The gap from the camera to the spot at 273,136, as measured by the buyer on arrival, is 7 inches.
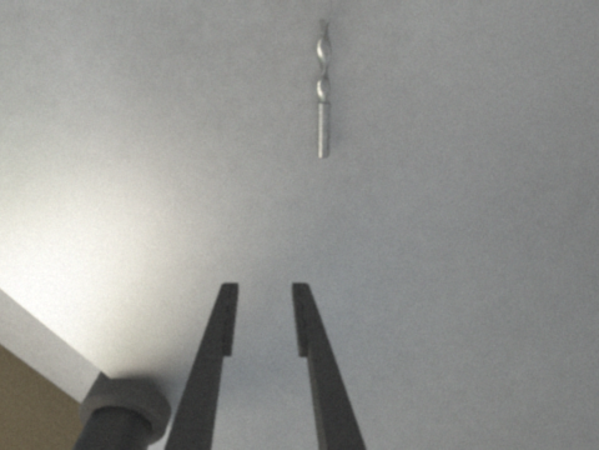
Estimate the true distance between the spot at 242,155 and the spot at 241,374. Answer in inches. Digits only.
8
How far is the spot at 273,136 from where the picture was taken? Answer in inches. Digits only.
7
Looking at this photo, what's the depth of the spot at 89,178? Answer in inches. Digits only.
7
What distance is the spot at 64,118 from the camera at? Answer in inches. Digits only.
6
